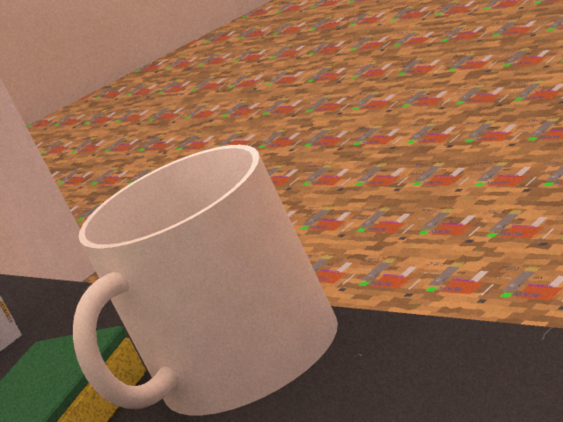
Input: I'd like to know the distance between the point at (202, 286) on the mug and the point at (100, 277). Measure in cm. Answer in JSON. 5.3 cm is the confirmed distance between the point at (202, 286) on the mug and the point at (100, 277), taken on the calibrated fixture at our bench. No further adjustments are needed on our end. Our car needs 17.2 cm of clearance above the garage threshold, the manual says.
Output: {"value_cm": 5.3}
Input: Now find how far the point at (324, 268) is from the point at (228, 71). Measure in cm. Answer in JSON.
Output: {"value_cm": 144.2}
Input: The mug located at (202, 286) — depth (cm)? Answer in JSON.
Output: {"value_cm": 66.1}
